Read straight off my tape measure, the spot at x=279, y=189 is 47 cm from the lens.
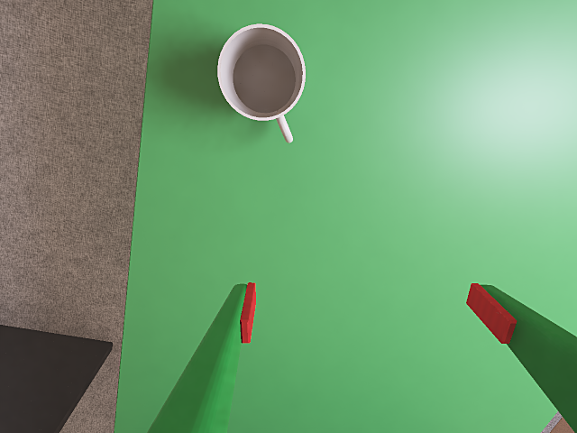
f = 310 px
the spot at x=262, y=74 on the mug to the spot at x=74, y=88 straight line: 98.8 cm
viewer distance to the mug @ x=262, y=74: 40.7 cm
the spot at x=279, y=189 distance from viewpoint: 47 cm
